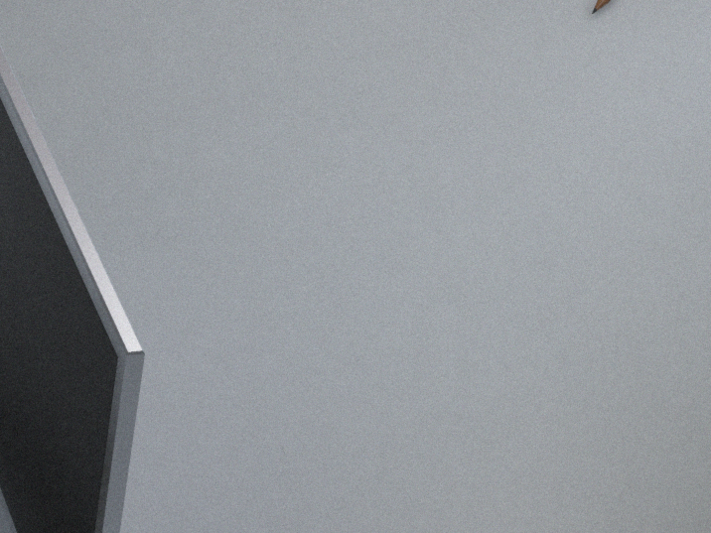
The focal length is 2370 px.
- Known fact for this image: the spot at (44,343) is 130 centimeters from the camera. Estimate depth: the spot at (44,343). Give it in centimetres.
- I'll go with the given 130 centimetres.
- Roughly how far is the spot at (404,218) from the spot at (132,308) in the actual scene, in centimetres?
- I get 20.1 centimetres.
